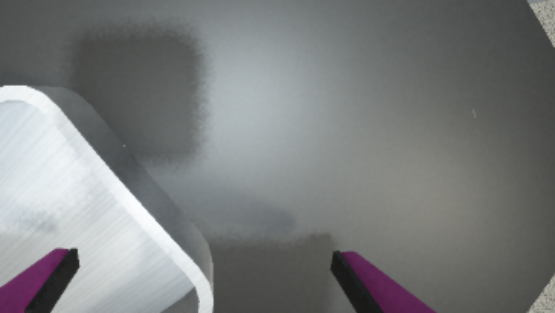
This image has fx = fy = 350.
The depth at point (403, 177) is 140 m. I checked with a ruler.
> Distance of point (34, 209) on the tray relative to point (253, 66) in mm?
roughly 102 mm
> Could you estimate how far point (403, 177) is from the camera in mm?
I think there's been a mix-up: it looks like 144 mm, not 140 m.
